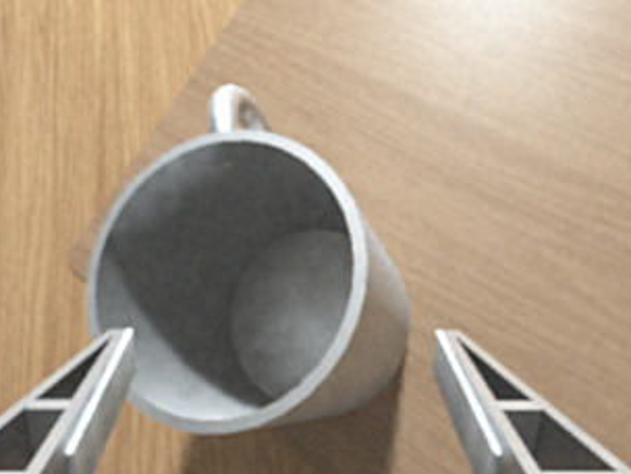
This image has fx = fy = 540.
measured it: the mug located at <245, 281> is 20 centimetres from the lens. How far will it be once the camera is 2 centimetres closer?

18 centimetres

